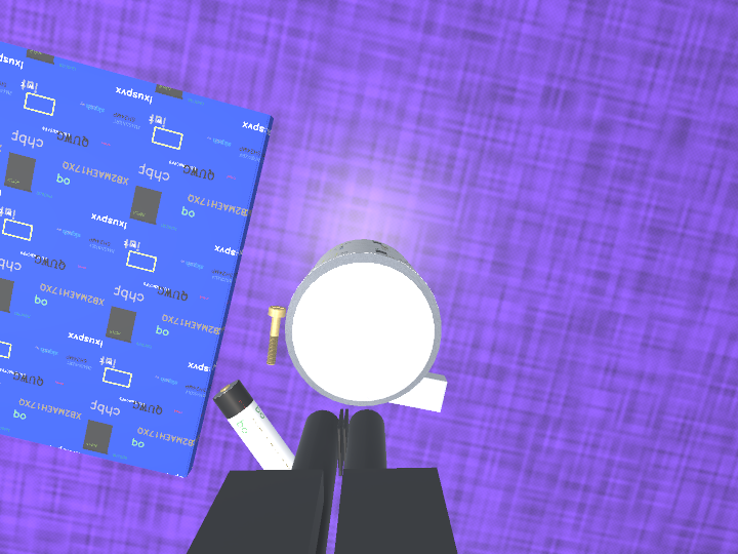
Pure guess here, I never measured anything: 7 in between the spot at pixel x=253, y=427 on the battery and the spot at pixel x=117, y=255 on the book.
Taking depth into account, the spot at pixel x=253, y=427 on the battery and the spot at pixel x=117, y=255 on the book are 6 in apart.
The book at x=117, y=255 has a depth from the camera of 13 in.
